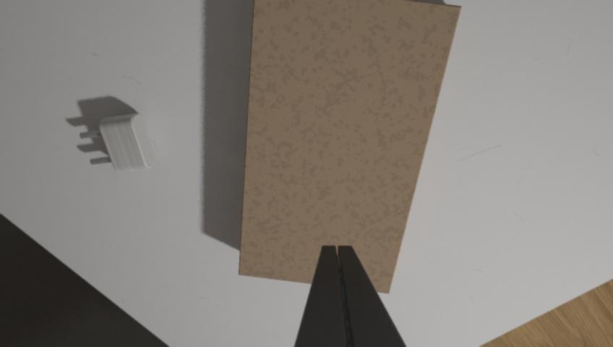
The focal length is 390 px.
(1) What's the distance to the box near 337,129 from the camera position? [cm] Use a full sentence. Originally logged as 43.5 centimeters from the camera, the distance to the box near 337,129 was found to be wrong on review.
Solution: The range from the camera to the box near 337,129 is 23.1 centimeters.
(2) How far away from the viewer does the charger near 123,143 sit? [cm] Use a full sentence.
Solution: Seen from the camera, the charger near 123,143 lies at a depth of 25.4 centimeters.
